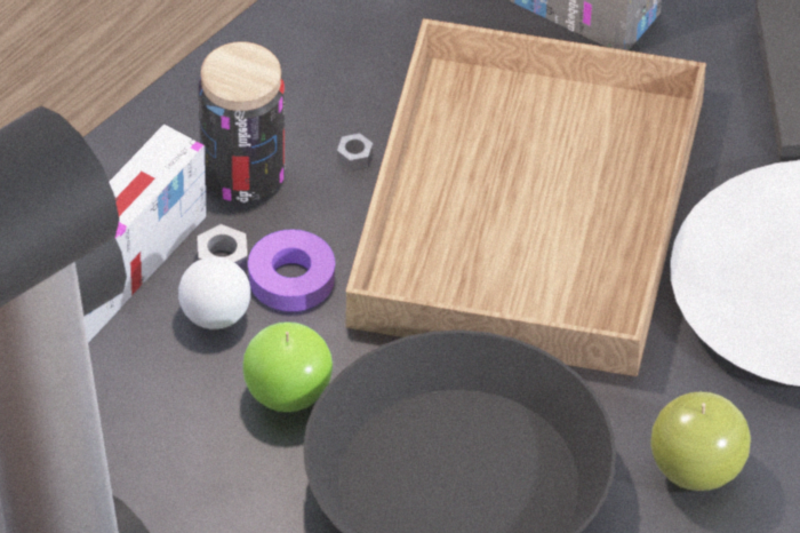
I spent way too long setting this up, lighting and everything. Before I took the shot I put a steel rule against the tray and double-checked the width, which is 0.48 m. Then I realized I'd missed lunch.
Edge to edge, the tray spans 0.48 m.
